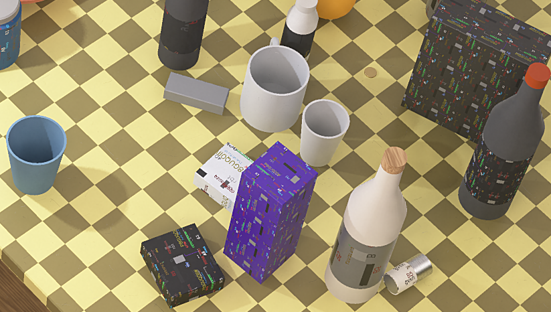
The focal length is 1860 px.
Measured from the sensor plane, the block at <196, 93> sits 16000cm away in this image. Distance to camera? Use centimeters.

I think there's been a mix-up: it looks like 264cm, not 16000cm.

